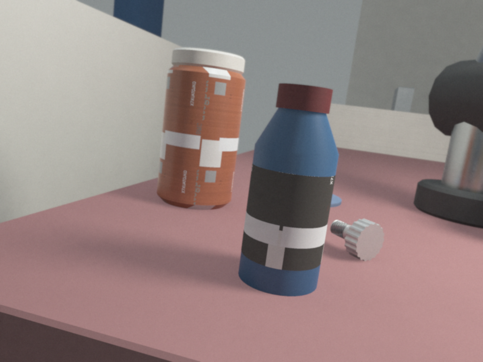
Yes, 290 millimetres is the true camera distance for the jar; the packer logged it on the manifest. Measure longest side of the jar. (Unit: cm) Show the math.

Depth = 29.0 cm (from the question)
Endpoints: (193, 209), (209, 49)
Size in the image = sqrt((209 - 193)^2 + (209 - 49)^2) = 161 px
Focal length ≈ 410 px
True size = depth * size in the image / focal length = 29.0 * 161 / 410 = 11.4 cm
